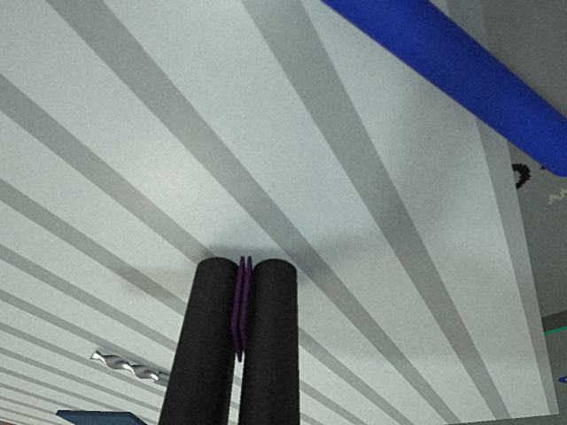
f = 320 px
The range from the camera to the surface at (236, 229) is 91 mm.
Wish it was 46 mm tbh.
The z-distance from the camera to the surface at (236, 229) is 91 mm.
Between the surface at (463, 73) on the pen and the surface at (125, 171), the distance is 74 mm.
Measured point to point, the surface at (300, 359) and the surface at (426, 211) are 101 mm apart.
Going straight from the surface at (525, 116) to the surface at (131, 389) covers 226 mm.
